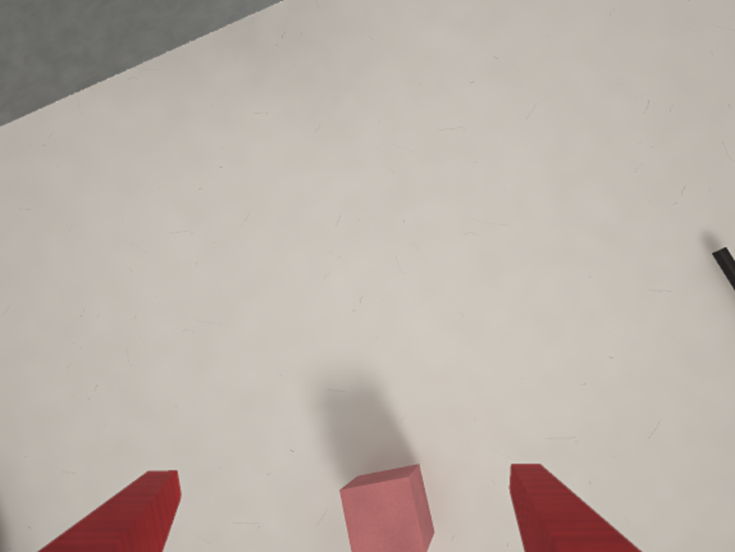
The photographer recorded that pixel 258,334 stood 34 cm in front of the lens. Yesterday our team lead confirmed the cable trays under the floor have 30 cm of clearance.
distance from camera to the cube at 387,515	27 cm.
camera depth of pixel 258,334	34 cm.
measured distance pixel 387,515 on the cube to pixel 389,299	11.8 cm.
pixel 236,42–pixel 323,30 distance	6.2 cm.
